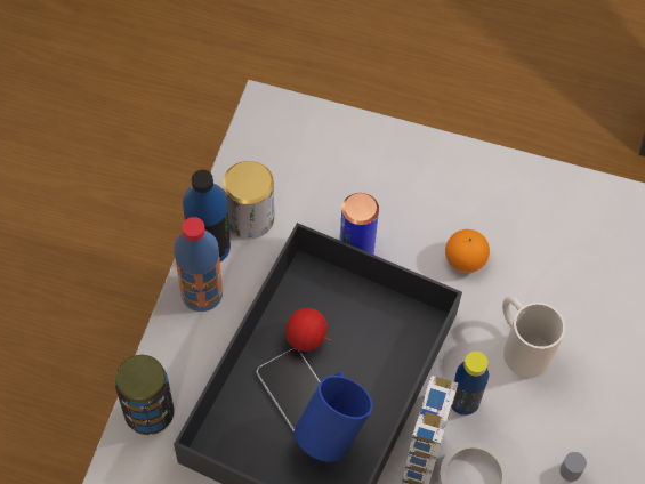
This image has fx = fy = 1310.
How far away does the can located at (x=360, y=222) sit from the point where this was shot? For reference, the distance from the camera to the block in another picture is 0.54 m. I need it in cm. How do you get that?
Real size ≈ 5.2 cm
Edges: (341, 220), (377, 224)
Size in the image = √((377 - 341)² + (224 - 220)²) = 36 px
Distance from the camera = focal length · real size / size in the image = 1310 · 5.2 / 36 = 189.2 cm
